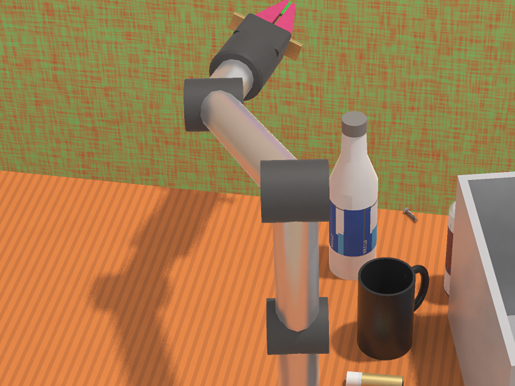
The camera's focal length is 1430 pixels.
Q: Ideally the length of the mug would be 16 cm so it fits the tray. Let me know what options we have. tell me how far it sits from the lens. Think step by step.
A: Physical span ~ 12.1 cm
Edges: (389, 359), (394, 258)
Span in pixels = sqrt((394 - 389)**2 + (359 - 258)**2) = 101 px
Distance = focal length * physical span / span in pixels = 1430 * 12.1 / 101 = 171.3 cm
